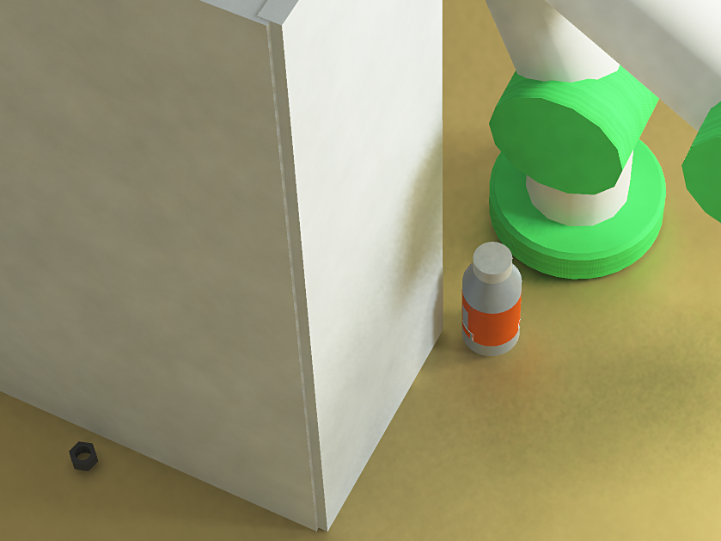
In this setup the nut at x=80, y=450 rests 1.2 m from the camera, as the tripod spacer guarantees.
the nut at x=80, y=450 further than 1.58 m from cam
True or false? False.
